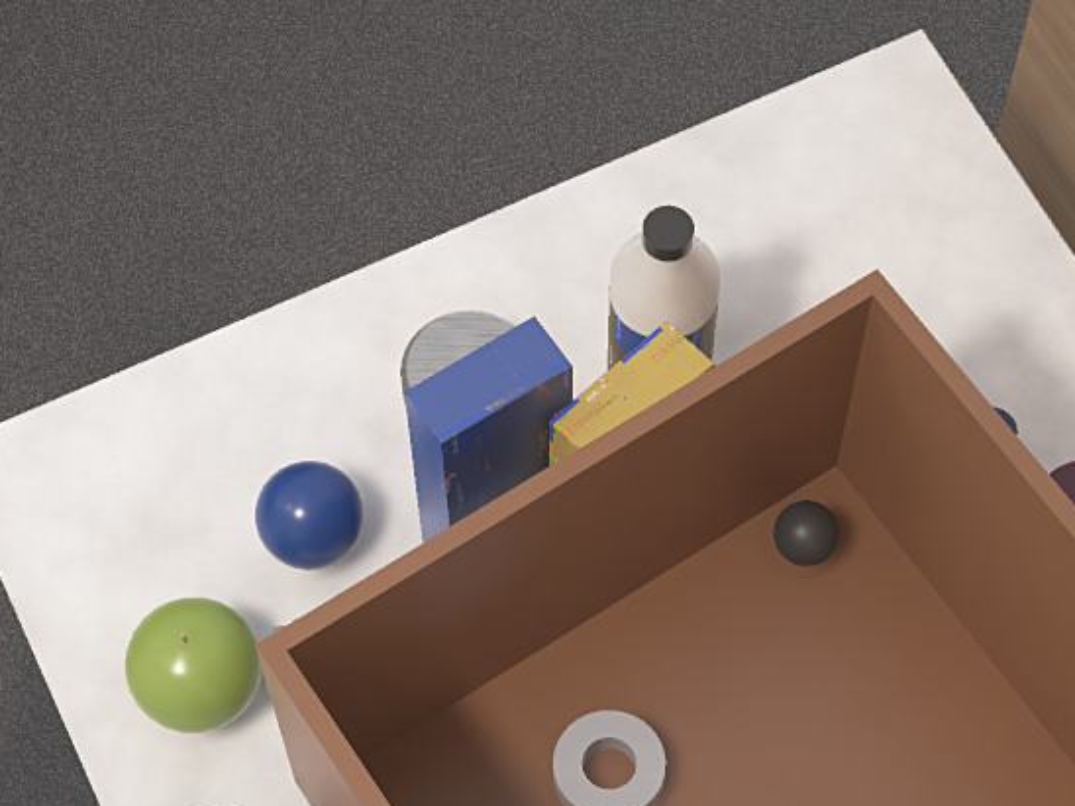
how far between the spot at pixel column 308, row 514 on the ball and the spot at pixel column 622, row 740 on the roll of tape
Estimated: 0.8 feet.
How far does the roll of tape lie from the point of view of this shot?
Around 5 feet.
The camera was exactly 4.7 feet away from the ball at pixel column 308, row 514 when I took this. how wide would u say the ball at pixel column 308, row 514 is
0.2 feet
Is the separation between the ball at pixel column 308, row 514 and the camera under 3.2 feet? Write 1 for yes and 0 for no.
0
